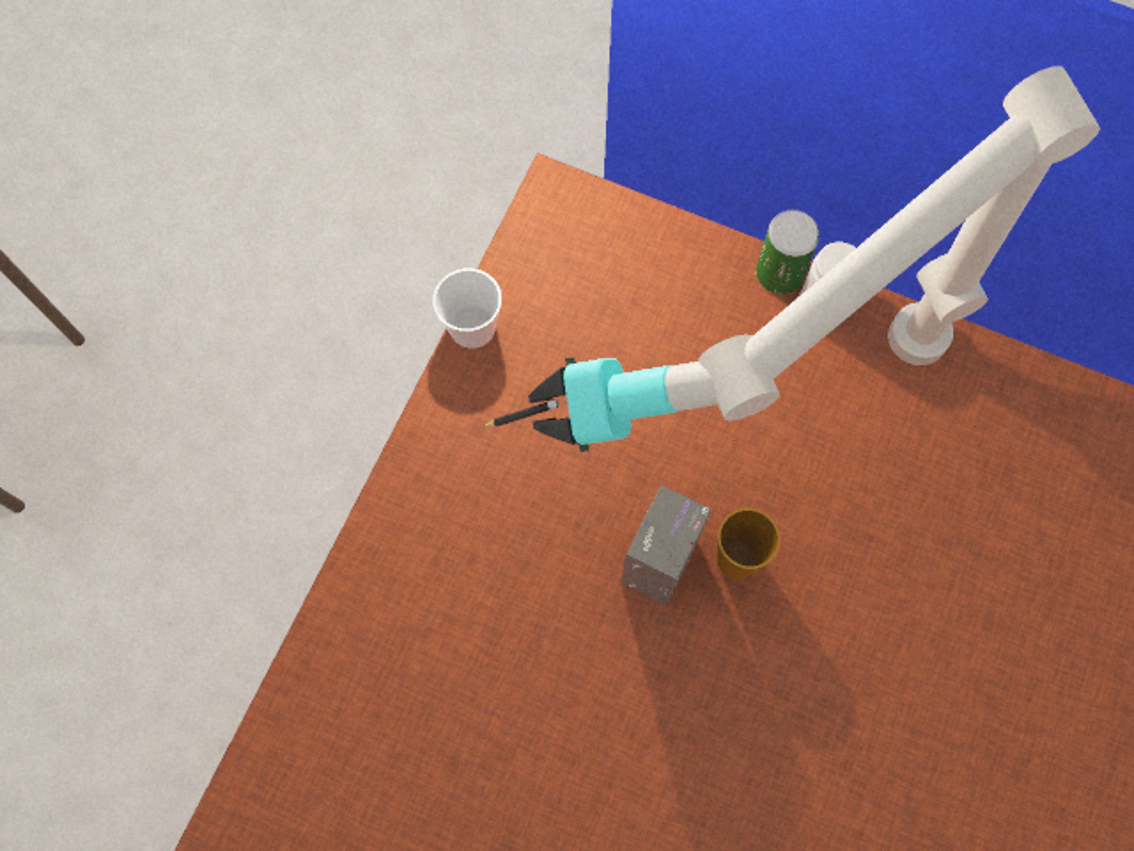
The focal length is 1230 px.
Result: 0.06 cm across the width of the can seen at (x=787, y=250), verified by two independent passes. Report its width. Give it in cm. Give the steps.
0.06 cm can't be right, so I'll go by the picture.
Distance ≈ 157.1 cm
Edge pixels: (764, 242), (810, 261)
Span in the image = √((810 − 764)² + (261 − 242)²) = 50 px
Real span = distance × span in the image ÷ focal length = 157.1 × 50 ÷ 1230 = 6.4 cm
